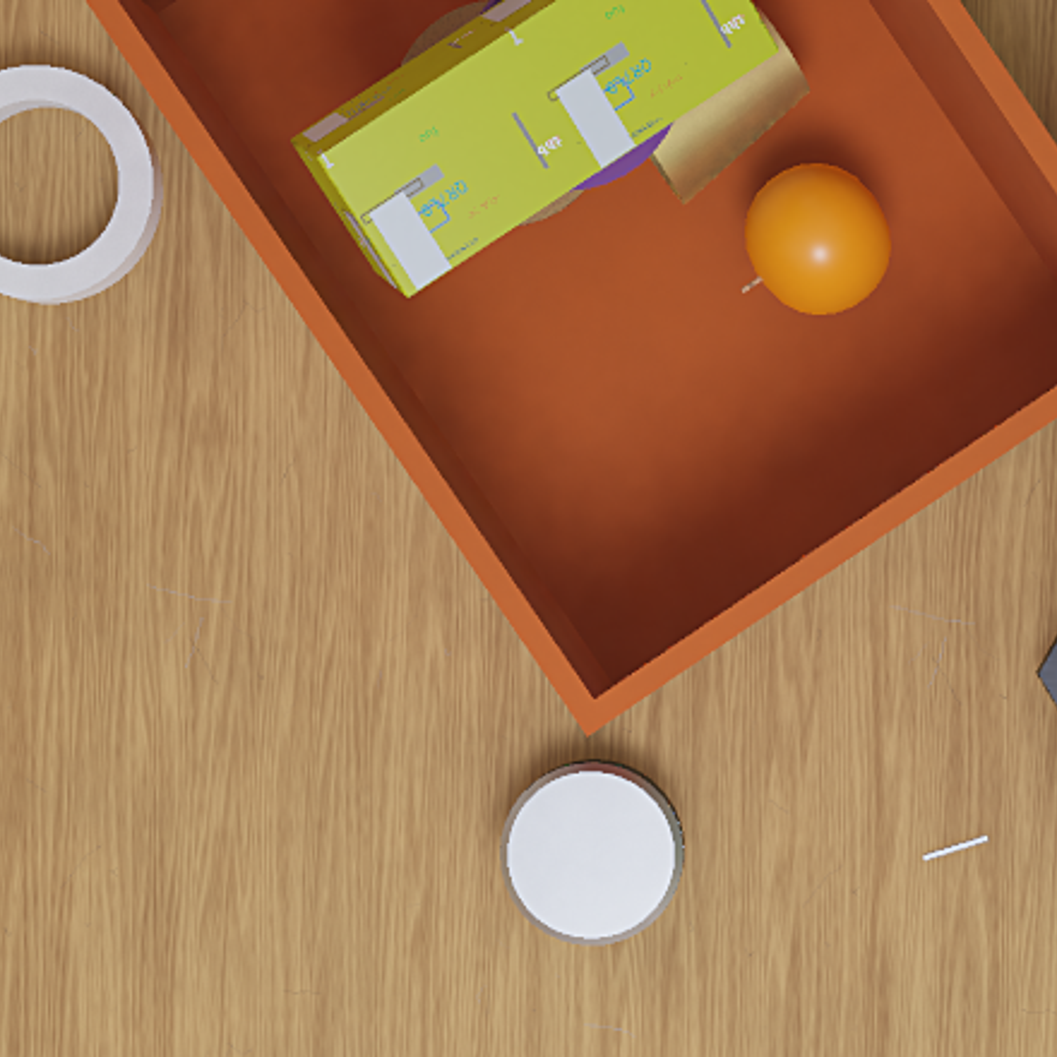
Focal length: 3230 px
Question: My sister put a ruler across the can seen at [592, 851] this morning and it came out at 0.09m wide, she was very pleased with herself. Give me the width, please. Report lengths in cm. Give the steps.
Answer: True size = 9.0 cm (your figure)
There's nothing to calculate: the width is 9.0 cm.
